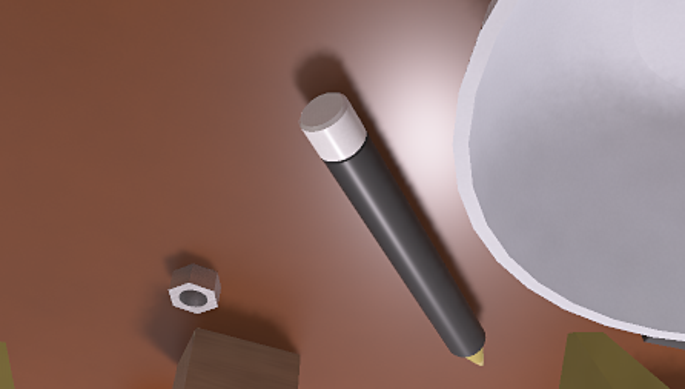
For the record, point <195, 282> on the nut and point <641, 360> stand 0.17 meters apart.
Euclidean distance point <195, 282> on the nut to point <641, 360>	0.17 meters
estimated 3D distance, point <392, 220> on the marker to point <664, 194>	0.071 meters
